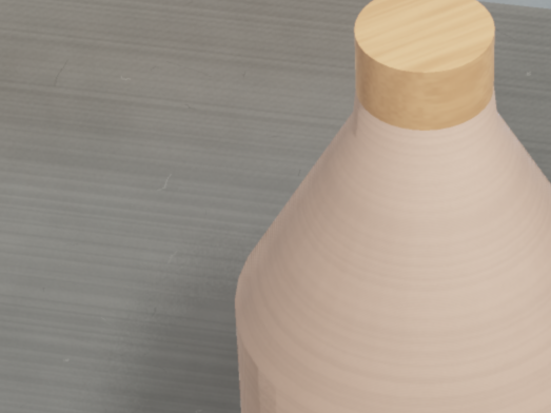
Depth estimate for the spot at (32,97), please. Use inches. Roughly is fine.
~34 inches
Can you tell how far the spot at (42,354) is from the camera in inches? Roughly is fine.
~37 inches
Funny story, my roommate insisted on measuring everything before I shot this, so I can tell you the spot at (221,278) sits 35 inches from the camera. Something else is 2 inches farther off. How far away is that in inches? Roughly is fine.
37 inches
